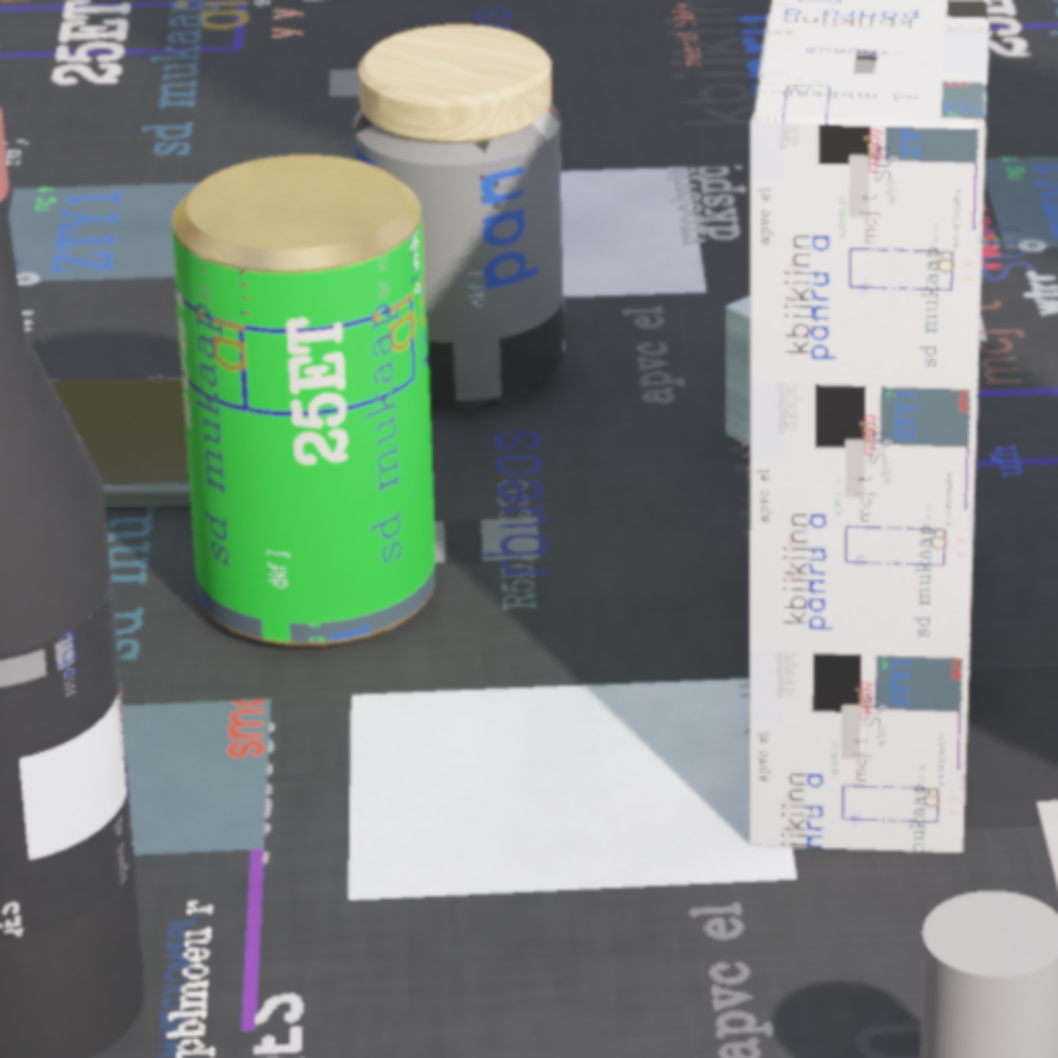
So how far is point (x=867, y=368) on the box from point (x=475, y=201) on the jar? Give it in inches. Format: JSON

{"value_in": 10.4}

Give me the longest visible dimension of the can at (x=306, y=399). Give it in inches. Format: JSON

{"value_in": 5.3}

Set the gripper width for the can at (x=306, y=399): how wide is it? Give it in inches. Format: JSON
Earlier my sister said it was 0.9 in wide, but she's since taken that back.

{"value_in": 2.5}

